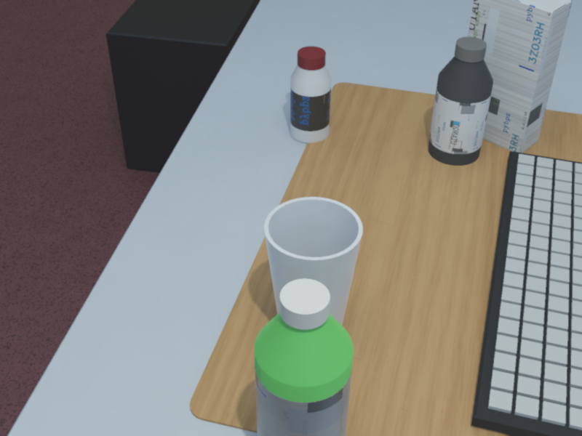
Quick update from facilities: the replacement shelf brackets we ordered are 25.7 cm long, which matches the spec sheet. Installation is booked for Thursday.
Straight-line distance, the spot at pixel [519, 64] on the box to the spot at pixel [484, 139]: 10.3 cm.
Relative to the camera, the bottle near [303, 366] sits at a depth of 46.7 cm.
